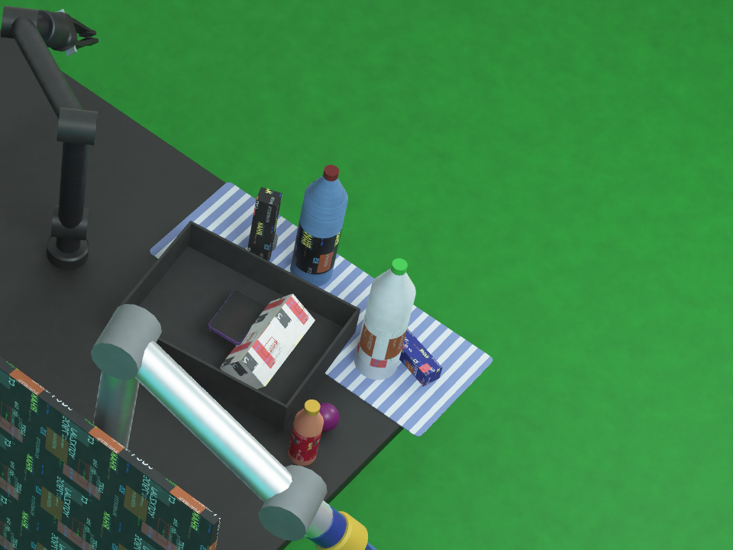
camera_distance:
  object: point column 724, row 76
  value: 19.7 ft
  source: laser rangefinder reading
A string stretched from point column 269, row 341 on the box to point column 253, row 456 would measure 1.9 ft.
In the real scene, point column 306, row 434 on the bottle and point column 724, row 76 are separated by 6.9 ft, point to point.
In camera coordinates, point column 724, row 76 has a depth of 19.7 ft.
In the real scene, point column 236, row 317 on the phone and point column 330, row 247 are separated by 0.7 ft, point to point.
